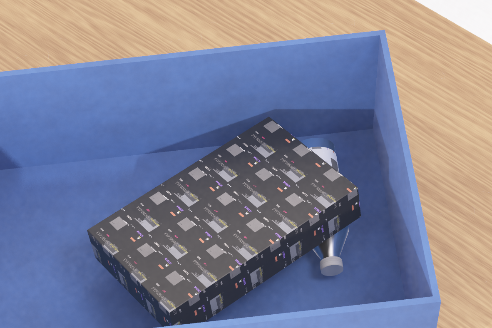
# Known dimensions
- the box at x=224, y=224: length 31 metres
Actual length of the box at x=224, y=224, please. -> I think there's been a mix-up: it looks like 0.31 metres, not 31 metres.
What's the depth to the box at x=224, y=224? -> Roughly 1.86 metres.
